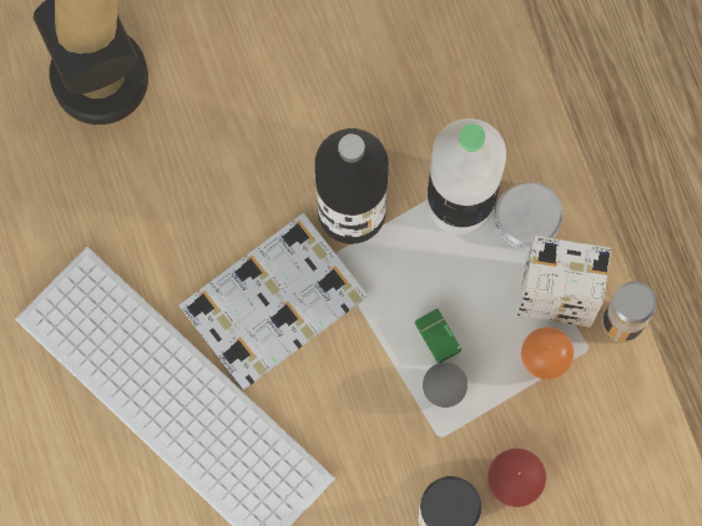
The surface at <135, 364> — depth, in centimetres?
296 cm
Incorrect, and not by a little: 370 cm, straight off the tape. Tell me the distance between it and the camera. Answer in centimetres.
370 cm
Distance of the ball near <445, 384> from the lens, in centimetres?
364 cm
